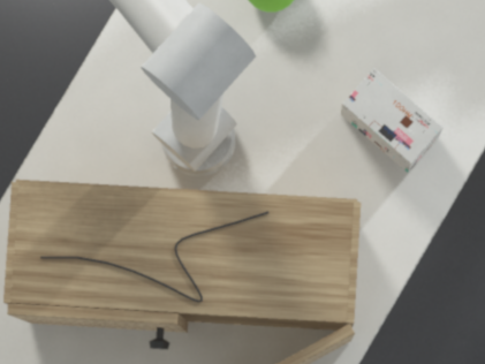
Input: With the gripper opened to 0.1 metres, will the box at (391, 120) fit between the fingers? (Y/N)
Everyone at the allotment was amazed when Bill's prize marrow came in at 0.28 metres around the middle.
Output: Y.
